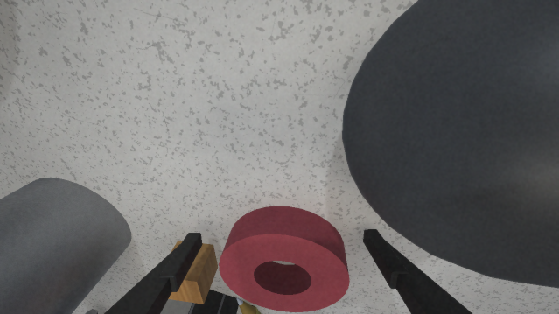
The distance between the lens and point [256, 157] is 10.4 cm.
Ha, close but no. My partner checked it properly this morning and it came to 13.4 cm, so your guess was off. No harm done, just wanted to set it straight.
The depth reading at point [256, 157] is 13.4 cm.
